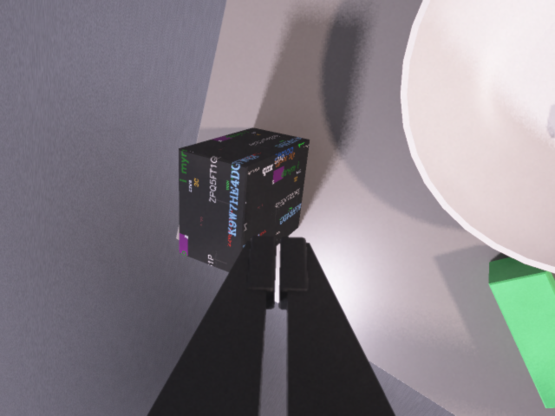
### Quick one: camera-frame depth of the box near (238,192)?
Approx. 21.6 cm.

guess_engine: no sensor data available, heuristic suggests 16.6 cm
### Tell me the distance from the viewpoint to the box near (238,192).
Approx. 21.6 cm.

